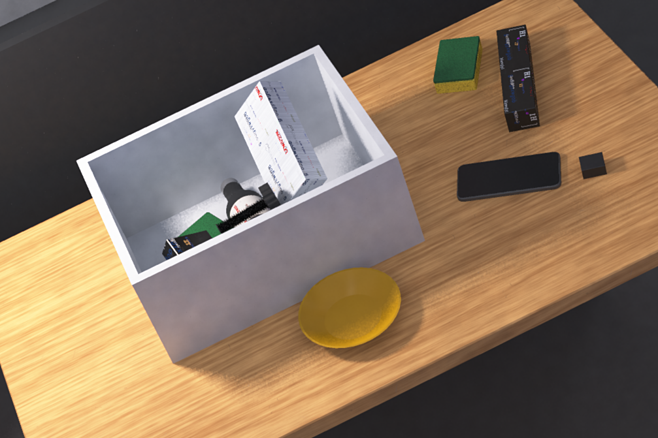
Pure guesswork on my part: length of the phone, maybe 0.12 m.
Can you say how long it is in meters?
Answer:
0.15 m
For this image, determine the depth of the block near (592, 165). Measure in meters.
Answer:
2.34 m
